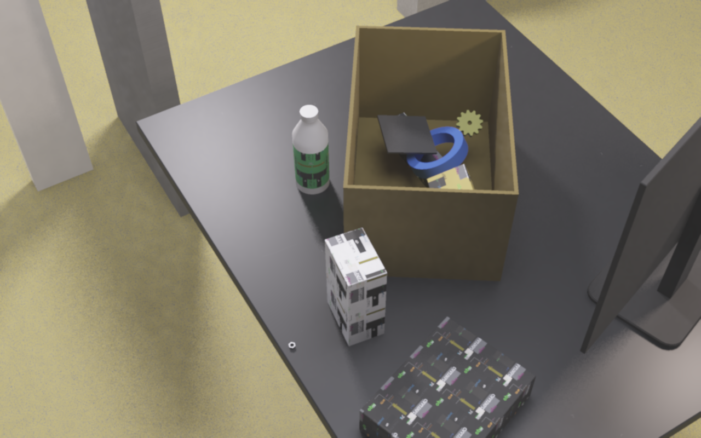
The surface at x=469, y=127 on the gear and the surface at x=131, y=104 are 1.42 meters apart.
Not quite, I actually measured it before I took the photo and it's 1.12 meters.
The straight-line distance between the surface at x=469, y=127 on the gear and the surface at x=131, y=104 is 1.12 meters.
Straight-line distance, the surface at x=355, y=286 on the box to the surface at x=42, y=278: 1.24 meters.
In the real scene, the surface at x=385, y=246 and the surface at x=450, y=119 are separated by 0.31 meters, point to point.
